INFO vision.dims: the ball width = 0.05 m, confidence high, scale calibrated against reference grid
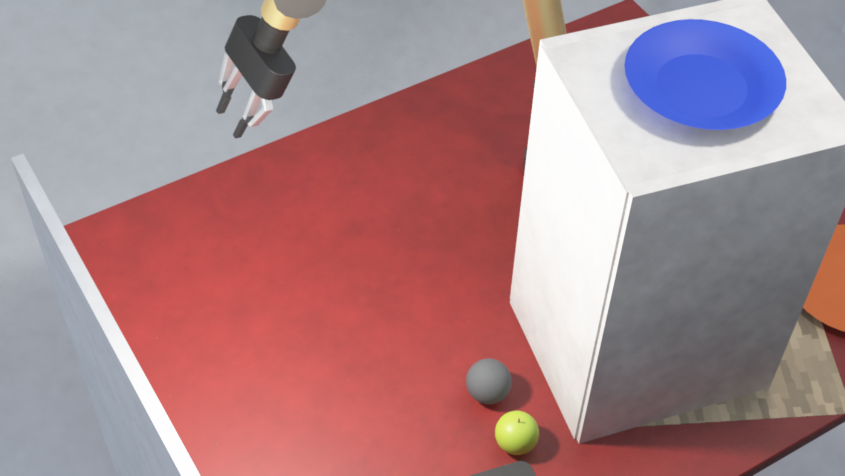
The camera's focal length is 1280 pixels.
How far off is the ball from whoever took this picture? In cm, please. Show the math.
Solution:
Physical size = 5.0 cm (from the question)
Edges: (466, 381), (510, 381)
Apparent size = 510 - 466 = 44 px
Distance from the camera = focal length · physical size / apparent size = 1280 · 5.0 / 44 = 145.5 cm
